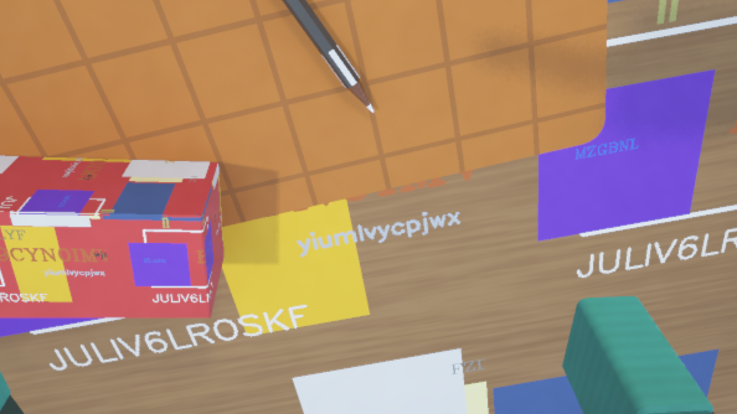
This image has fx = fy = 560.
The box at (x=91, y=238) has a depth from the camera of 25.9 centimeters.
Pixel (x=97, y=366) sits 37.6 centimeters from the camera.
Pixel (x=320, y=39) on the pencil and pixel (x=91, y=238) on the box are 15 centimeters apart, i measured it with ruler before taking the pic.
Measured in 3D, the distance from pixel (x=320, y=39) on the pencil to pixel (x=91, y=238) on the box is 15 centimeters.
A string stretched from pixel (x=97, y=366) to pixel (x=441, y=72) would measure 31.1 centimeters.
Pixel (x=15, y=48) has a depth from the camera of 27.9 centimeters.
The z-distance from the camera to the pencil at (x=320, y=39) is 28.1 centimeters.
